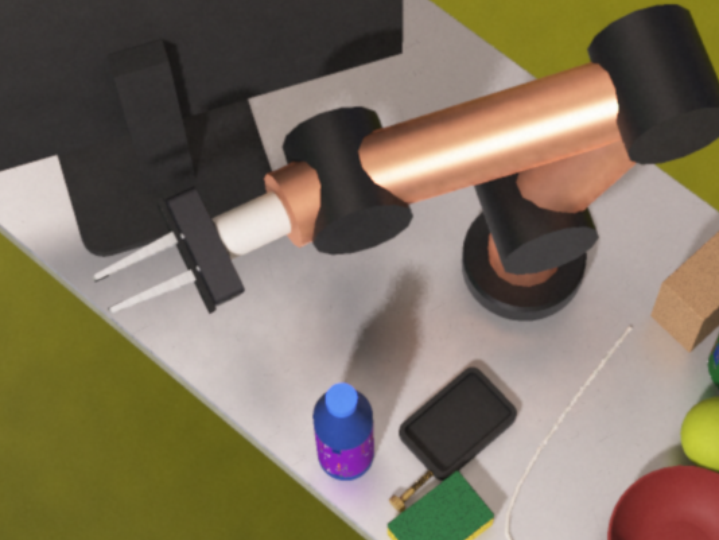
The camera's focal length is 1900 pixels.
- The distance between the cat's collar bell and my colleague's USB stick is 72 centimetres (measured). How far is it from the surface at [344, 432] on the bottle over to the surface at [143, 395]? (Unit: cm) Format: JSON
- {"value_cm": 97}
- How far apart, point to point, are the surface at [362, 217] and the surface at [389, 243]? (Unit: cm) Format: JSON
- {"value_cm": 26}
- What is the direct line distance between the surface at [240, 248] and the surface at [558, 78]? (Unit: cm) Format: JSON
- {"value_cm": 34}
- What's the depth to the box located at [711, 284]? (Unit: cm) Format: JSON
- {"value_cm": 192}
